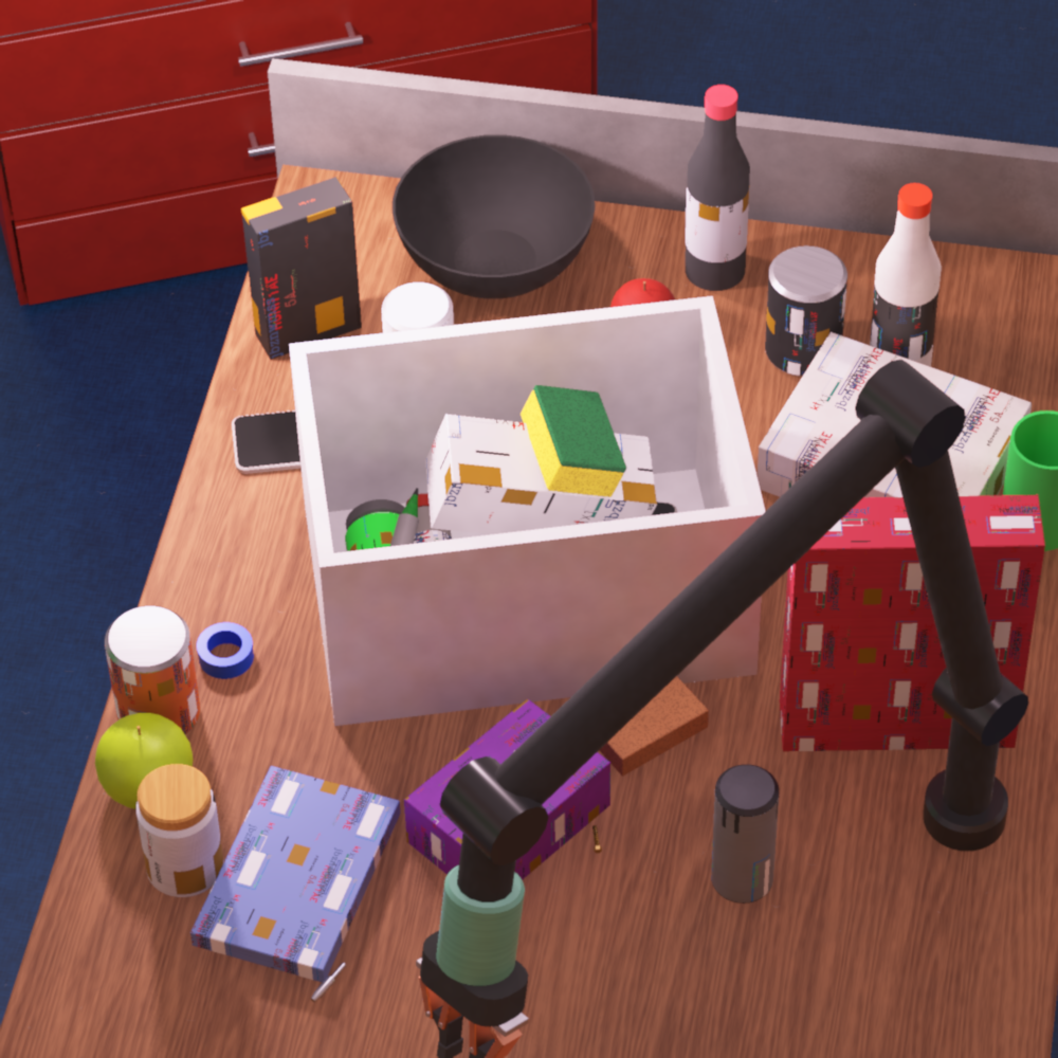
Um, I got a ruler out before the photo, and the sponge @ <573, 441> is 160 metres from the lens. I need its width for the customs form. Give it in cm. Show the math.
160 metres can't be right, so I'll go by the picture.
Depth ≈ 309.7 cm
Edges: (536, 454), (611, 427)
Apparent size = √((611 − 536)² + (454 − 427)²) = 80 px
Focal length ≈ 3540 px
Physical size = depth × apparent size / focal length = 309.7 × 80 / 3540 = 7.0 cm
